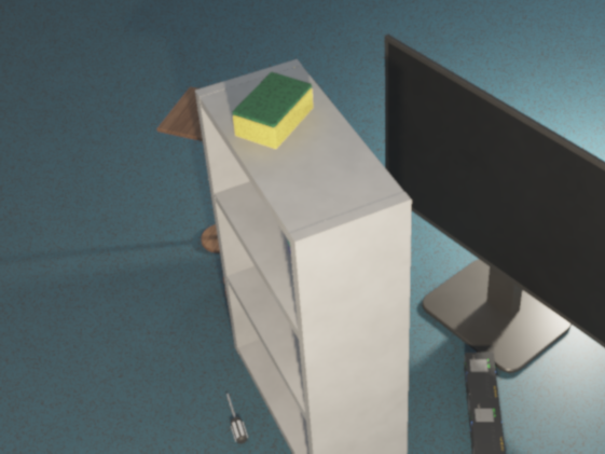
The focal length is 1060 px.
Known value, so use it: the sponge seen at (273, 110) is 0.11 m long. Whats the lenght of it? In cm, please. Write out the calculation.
Actual size ≈ 11.0 cm, as given
Answer: 11.0 cm
